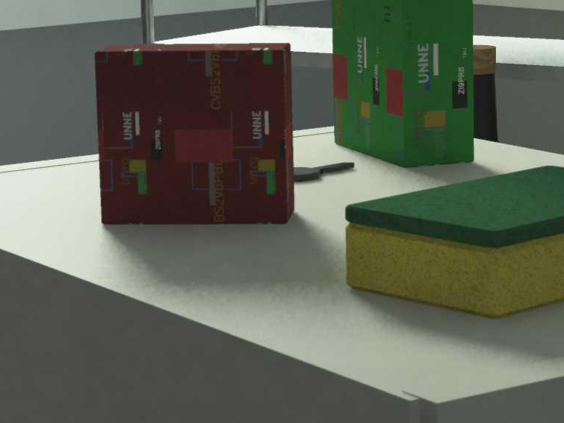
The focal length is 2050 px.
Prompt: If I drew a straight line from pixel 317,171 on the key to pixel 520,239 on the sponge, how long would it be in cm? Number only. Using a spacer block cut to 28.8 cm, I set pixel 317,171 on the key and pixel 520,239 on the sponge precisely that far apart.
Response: 28.8

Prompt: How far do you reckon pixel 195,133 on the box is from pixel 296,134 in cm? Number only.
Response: 25

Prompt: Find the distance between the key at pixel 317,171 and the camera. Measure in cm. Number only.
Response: 97.1

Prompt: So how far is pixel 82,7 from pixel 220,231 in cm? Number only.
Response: 398.7

